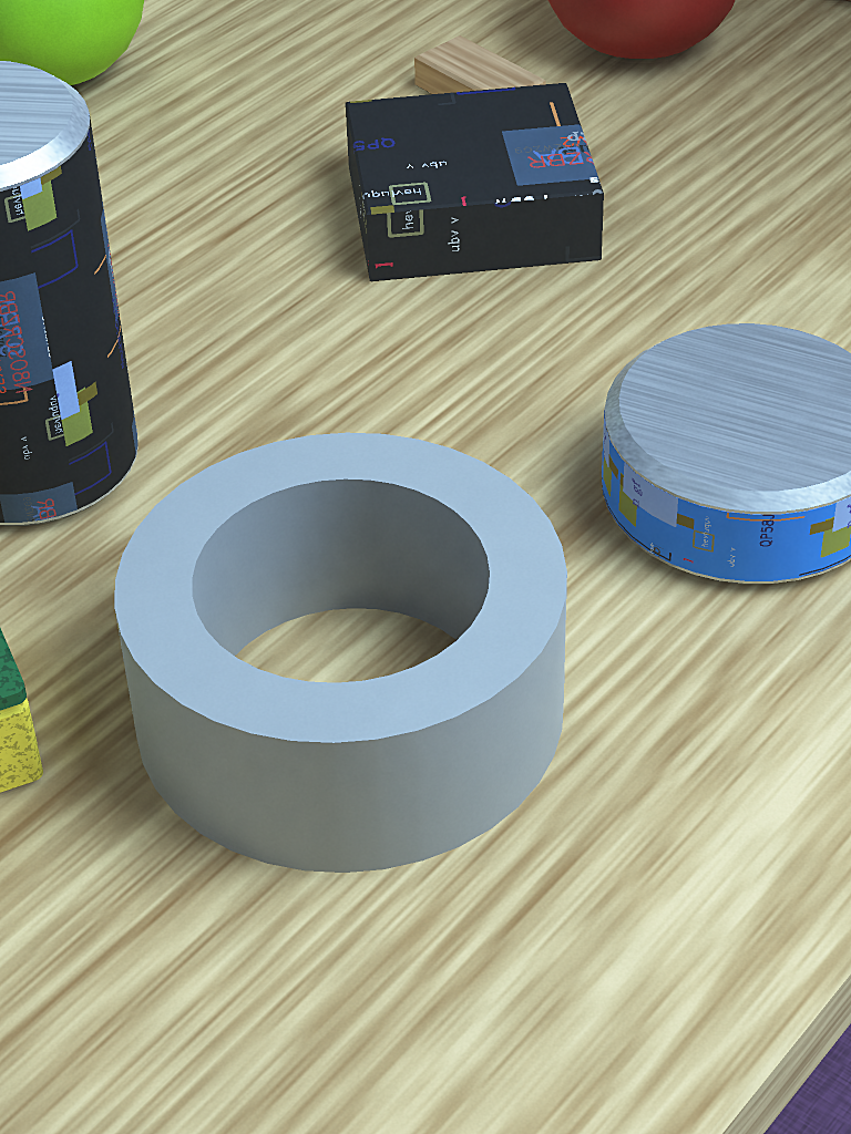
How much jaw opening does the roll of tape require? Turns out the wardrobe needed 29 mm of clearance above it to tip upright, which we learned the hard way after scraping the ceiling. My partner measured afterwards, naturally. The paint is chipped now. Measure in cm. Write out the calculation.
Distance ≈ 54.3 cm
Endpoints: (122, 652), (564, 652)
Span in pixels = 564 - 122 = 442 px
Focal length ≈ 2170 px
Physical span = distance * span in pixels / focal length = 54.3 * 442 / 2170 = 11.1 cm
